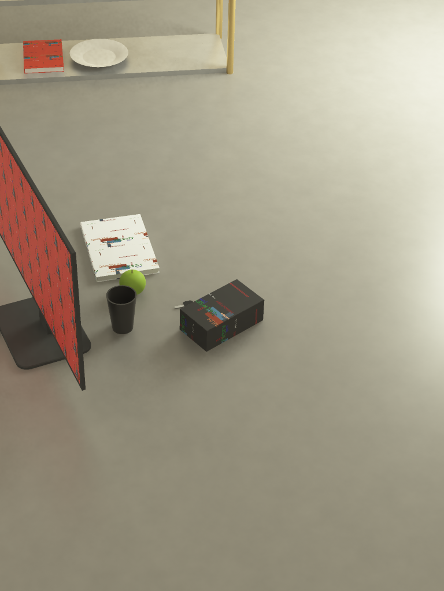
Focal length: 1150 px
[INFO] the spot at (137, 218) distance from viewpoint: 2.88 m.
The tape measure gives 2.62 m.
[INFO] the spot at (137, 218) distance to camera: 2.62 m.
